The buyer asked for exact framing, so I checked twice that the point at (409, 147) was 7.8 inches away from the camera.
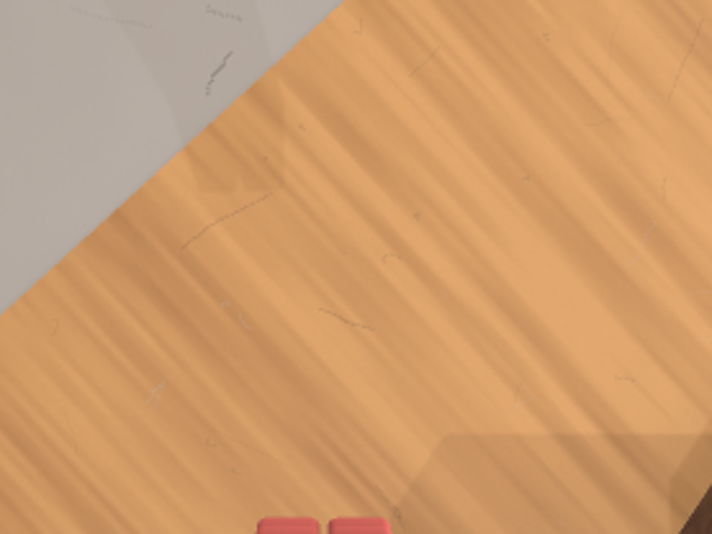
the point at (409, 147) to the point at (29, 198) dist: 3.4 inches
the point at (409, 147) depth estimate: 7.8 inches
